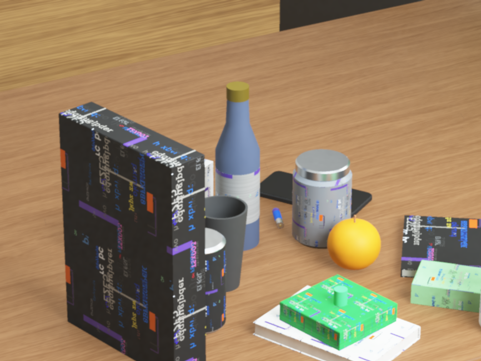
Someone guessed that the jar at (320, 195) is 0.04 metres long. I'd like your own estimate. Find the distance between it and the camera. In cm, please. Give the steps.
Actual size ≈ 13.4 cm
Edge pixels: (320, 248), (323, 149)
Apparent size = √((323 - 320)² + (248 - 149)²) = 99 px
Focal length ≈ 1990 px
Distance = focal length · actual size / apparent size = 1990 · 13.4 / 99 = 269.4 cm
